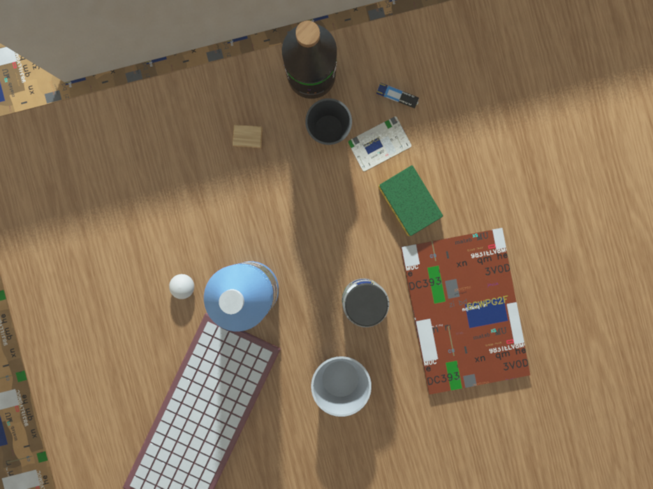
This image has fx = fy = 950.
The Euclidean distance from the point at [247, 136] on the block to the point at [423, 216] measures 297 millimeters.
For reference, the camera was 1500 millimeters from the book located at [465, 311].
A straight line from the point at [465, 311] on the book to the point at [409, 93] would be 353 millimeters long.
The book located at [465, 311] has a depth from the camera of 1500 millimeters.
